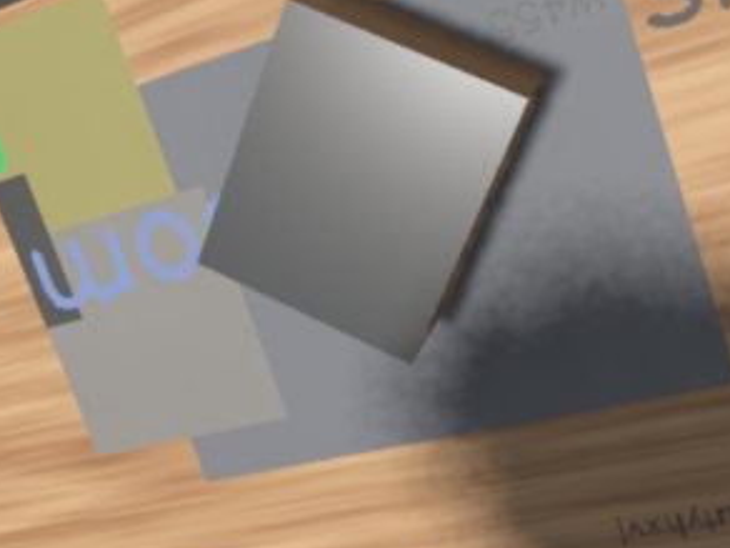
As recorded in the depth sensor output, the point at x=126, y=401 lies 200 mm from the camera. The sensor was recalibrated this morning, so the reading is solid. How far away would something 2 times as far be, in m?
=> Going by the figure you gave, it's 0.4 m.
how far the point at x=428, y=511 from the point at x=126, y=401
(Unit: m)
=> The distance from the point at x=428, y=511 to the point at x=126, y=401 is 0.051 m.
